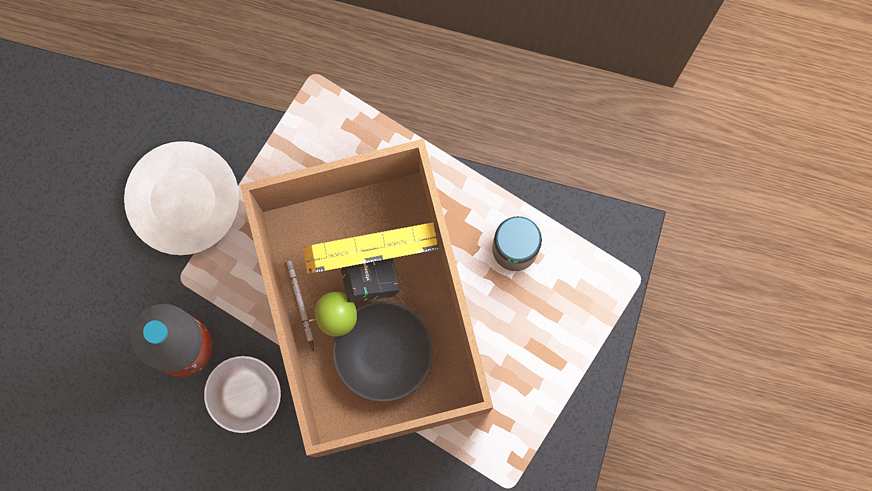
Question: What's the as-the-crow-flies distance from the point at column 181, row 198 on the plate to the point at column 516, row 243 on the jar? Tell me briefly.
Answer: approx 51 cm

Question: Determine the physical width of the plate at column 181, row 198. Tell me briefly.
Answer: 17 cm wide.

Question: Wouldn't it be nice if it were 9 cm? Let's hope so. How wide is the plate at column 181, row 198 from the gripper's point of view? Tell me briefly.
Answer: 17 cm or so.

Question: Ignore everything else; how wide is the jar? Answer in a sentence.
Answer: My estimate is 7 cm.

